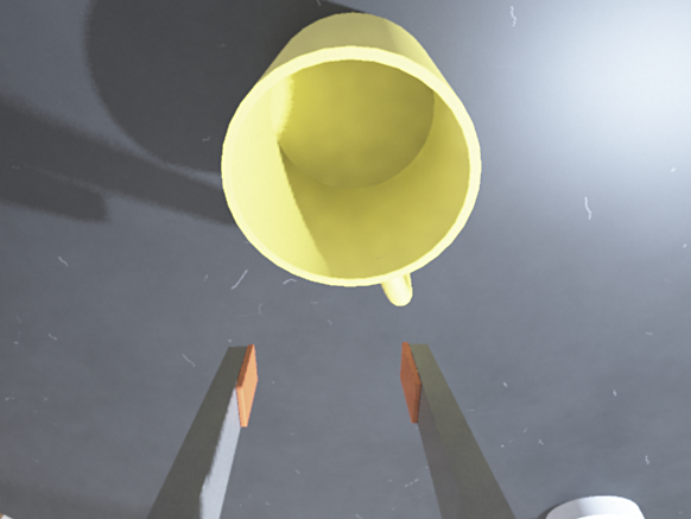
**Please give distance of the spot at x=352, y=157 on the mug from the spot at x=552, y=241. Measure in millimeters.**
Approximately 129 millimetres.

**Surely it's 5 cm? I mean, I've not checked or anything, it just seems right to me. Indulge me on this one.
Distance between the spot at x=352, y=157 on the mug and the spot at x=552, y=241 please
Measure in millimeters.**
Approximately 129 millimetres.

